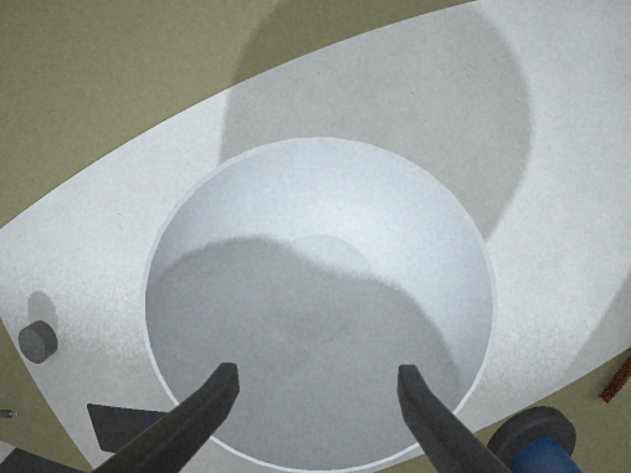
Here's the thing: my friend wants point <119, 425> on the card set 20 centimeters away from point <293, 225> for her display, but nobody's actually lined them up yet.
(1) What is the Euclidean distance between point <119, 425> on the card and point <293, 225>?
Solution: 24 centimeters
